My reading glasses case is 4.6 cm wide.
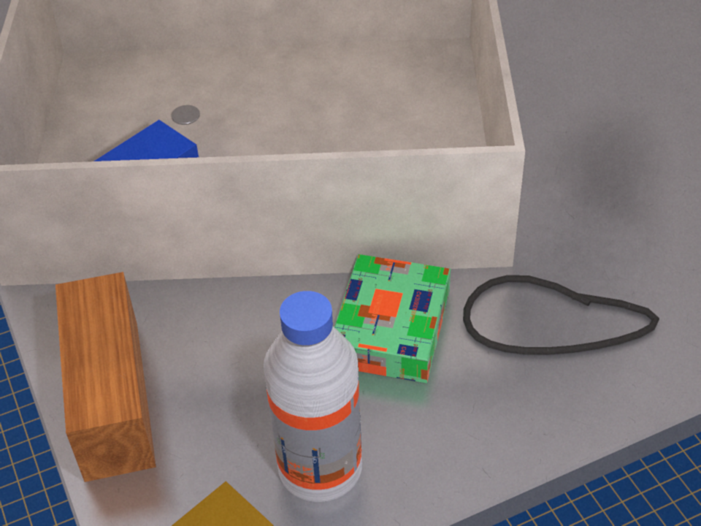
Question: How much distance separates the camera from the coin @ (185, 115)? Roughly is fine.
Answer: 102 cm

